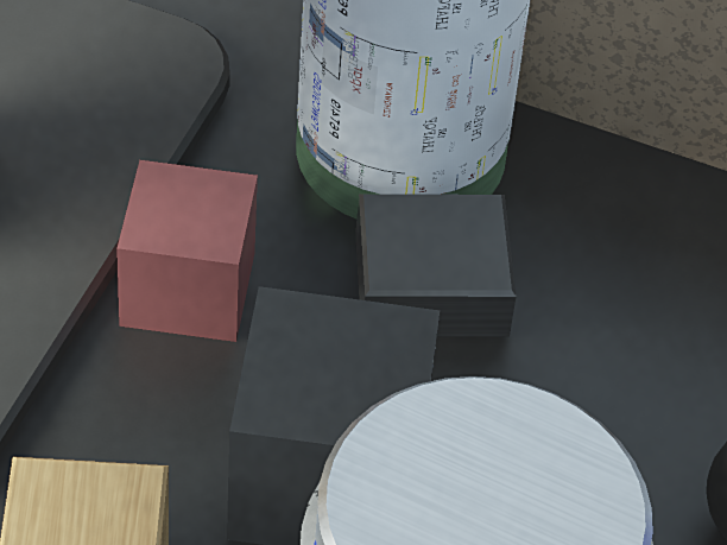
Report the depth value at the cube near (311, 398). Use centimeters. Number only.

66.2

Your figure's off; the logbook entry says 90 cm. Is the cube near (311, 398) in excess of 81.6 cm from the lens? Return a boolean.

true

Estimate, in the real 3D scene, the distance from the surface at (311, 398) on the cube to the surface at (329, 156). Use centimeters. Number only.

16.7

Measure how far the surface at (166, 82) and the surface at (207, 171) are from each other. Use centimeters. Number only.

9.6

